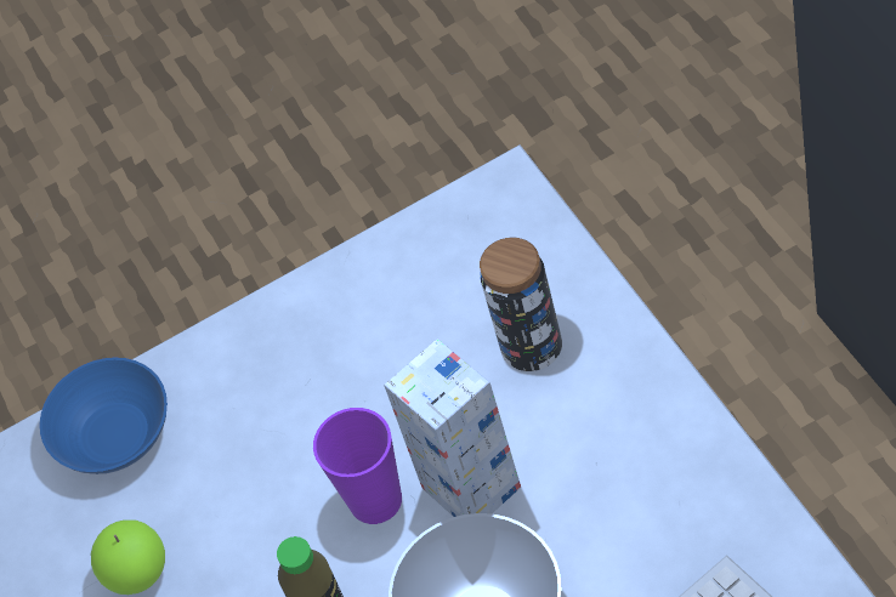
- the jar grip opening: 0.06 m
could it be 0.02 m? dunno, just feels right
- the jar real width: 0.06 m
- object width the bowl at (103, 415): 0.12 m
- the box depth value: 1.94 m
